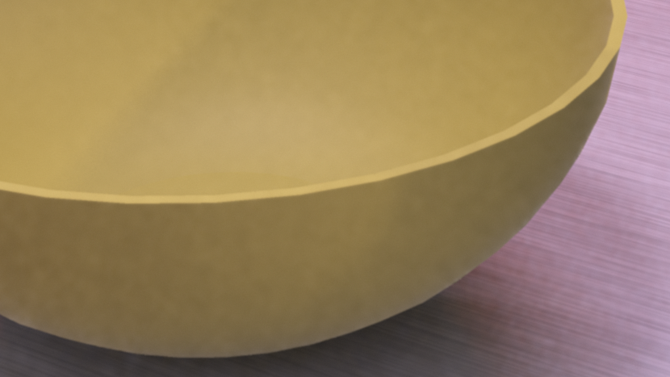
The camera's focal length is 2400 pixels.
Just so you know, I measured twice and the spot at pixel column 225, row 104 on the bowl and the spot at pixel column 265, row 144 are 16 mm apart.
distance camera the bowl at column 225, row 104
609 mm
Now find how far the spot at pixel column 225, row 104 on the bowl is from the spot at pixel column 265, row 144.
16 mm
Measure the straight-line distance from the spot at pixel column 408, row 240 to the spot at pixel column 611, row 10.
87 mm
